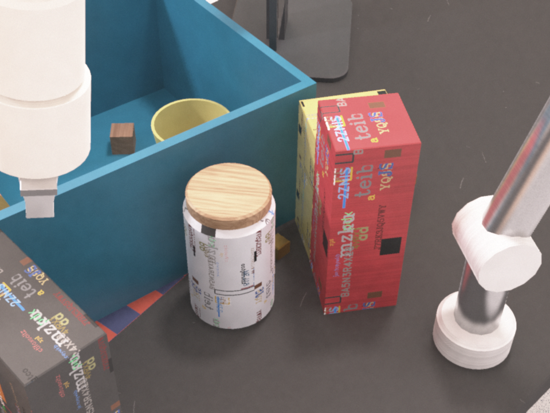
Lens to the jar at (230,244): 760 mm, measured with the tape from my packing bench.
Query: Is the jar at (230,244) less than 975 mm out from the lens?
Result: yep
